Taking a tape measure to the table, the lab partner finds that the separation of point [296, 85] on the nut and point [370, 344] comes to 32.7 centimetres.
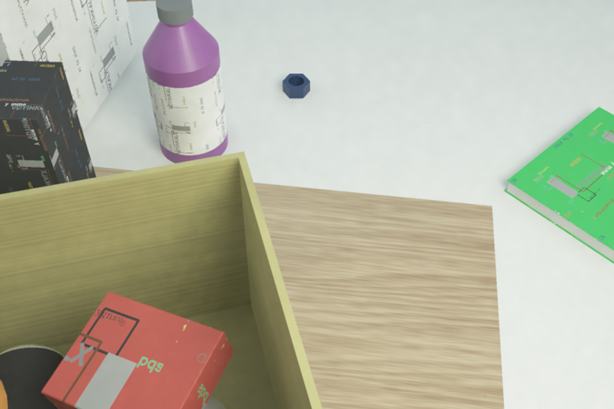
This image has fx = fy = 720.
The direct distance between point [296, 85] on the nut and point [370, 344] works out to 32.7 centimetres.
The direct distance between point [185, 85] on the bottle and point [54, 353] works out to 25 centimetres.
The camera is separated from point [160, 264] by 52.2 centimetres.
